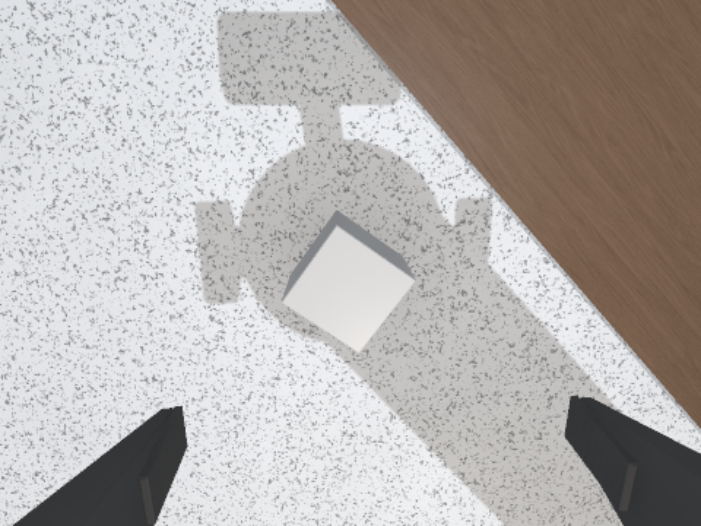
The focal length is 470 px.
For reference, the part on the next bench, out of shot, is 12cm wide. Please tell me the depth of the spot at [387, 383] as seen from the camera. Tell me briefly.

Along the camera's viewing axis, the spot at [387, 383] is 21.6cm out.

